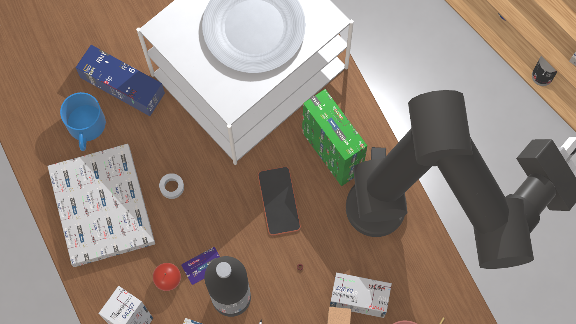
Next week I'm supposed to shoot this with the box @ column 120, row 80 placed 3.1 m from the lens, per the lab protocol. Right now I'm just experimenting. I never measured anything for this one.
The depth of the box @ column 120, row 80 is 2.76 m.
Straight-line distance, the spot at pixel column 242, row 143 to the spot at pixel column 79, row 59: 0.45 m.
